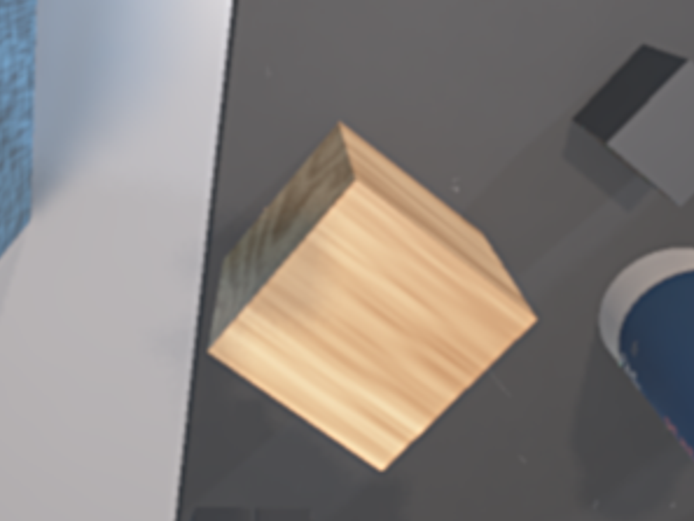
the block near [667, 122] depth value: 21 centimeters
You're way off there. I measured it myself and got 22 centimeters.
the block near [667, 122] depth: 22 centimeters
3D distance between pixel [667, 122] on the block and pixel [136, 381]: 102 centimeters
